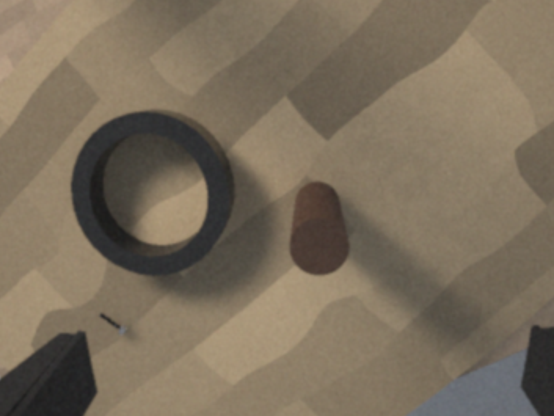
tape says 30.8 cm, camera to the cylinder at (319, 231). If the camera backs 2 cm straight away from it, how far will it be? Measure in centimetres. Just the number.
32.8
